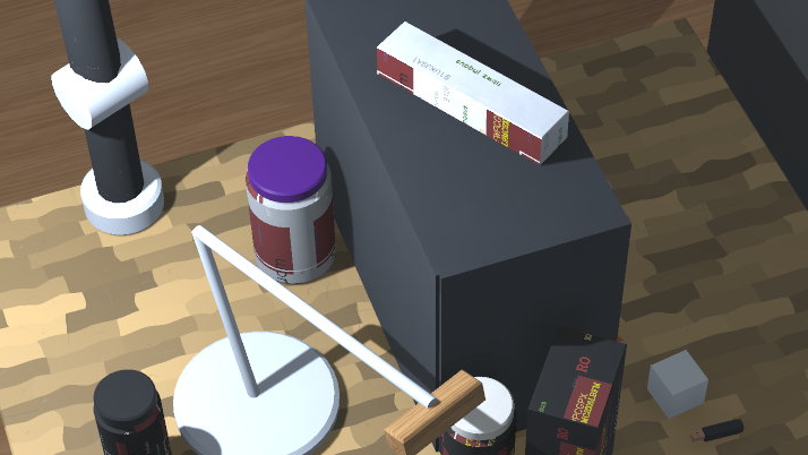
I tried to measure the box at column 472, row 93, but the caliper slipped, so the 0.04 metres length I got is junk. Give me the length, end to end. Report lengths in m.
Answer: Maybe 0.2 metres.
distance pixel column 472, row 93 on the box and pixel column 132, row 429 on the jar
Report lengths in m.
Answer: It's about 0.44 metres.
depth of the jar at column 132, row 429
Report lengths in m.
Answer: I'd estimate 1.84 metres.
